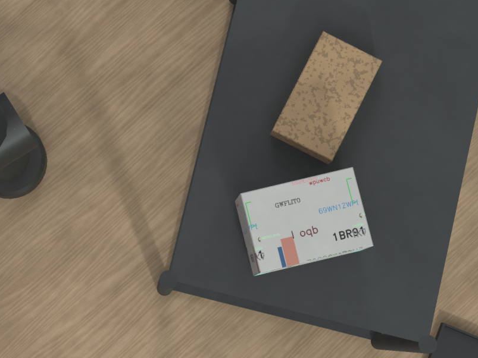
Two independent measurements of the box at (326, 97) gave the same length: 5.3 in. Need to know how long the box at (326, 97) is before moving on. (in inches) 5.3 in.
